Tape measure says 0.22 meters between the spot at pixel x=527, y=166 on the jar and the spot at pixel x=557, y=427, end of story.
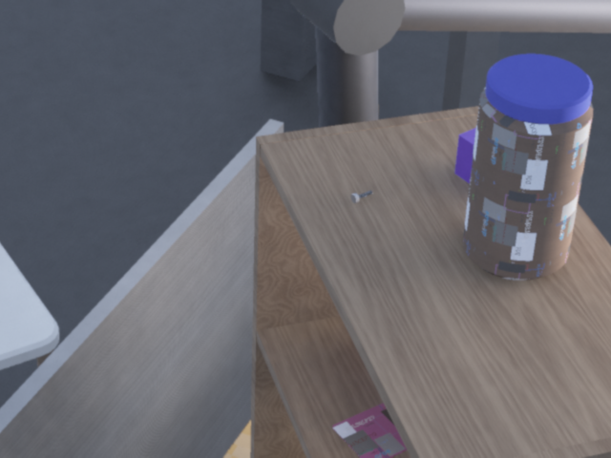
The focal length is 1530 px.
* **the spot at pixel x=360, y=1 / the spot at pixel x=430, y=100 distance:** 3.273 meters.
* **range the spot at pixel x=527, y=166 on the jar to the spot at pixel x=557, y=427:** 0.22 meters.
